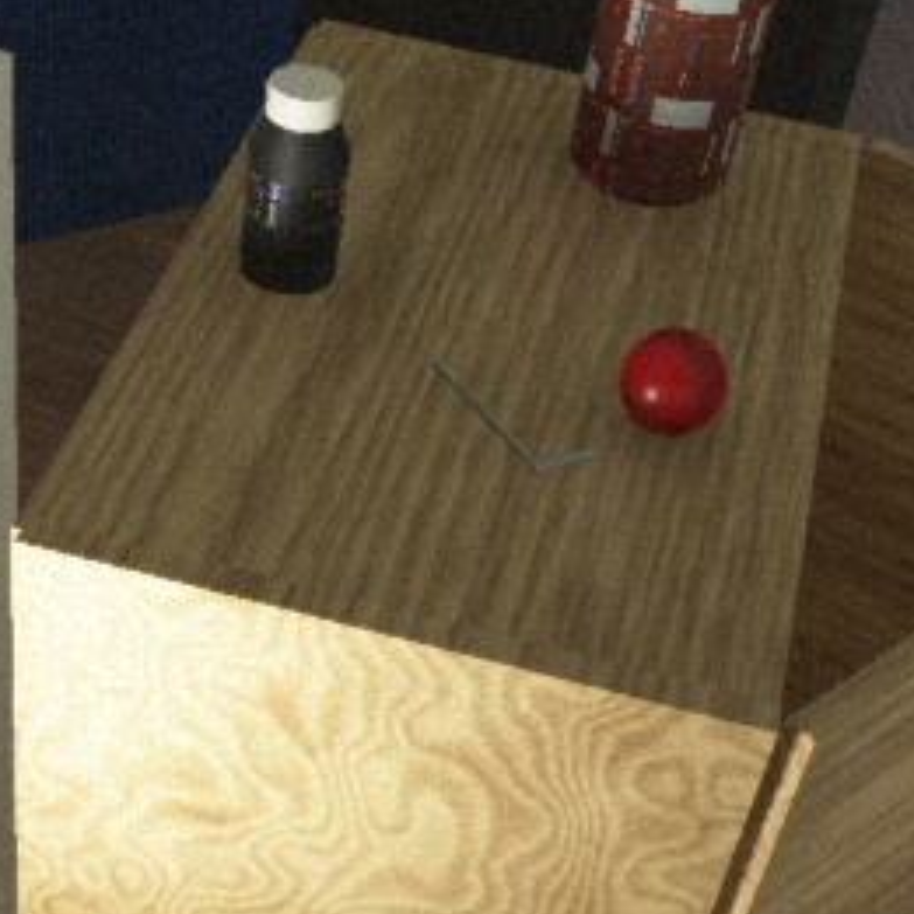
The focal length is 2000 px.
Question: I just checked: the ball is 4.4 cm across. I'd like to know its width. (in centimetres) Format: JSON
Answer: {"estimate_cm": 4.4}

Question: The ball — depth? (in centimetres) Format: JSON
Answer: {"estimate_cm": 84.3}

